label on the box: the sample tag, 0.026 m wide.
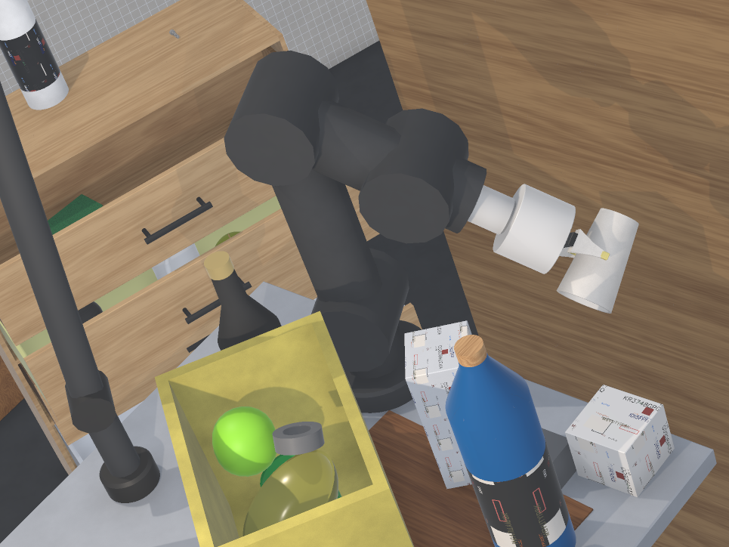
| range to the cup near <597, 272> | 2.13 m |
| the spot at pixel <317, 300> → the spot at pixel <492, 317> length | 0.71 m |
